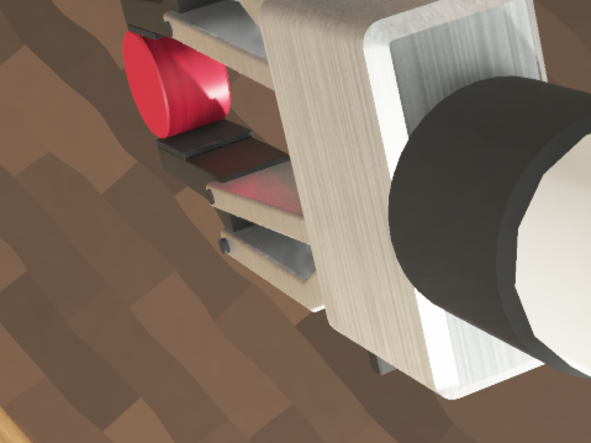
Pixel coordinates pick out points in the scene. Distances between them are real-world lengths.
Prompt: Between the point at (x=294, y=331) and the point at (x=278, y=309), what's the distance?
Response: approximately 1 inch

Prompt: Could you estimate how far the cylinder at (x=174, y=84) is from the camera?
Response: approximately 20 inches

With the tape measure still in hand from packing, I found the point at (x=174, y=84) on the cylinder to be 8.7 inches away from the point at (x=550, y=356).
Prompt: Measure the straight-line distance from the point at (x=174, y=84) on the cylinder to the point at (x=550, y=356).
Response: 8.7 inches

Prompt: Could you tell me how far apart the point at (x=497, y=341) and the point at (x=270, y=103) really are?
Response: approximately 53.7 inches

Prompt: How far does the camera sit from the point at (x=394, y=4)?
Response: approximately 13.9 inches

